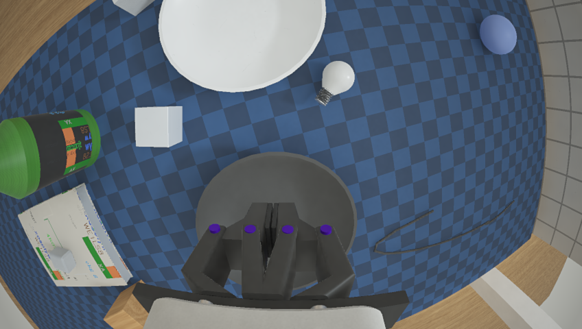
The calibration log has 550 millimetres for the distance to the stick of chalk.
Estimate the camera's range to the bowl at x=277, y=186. 218 millimetres from the camera.
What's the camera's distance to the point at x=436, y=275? 278 millimetres.
